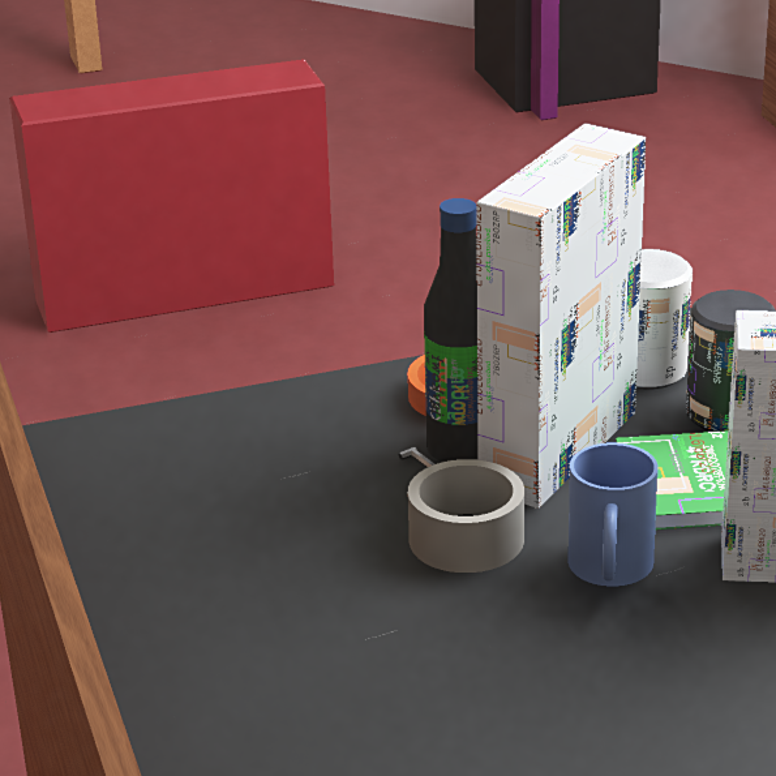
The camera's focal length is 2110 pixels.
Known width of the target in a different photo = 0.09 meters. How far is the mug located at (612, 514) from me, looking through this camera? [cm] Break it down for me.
Real size ≈ 6.7 cm
Edge pixels: (568, 512), (654, 516)
Apparent size = √((654 - 568)² + (516 - 512)²) = 86 px
Depth = focal length · real size / apparent size = 2110 · 6.7 / 86 = 164.4 cm
